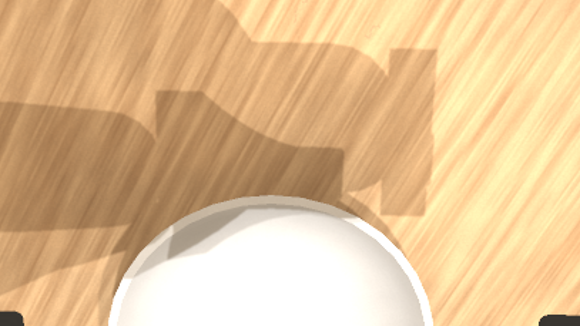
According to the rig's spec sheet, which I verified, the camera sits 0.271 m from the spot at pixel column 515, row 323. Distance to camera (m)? 0.271 m
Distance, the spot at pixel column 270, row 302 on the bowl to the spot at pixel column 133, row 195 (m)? 0.072 m
